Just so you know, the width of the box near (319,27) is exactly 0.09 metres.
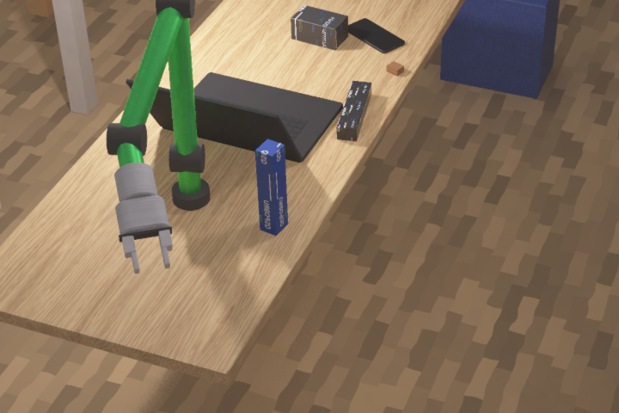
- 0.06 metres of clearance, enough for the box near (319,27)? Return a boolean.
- False
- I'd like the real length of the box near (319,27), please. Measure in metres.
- ~0.15 metres.
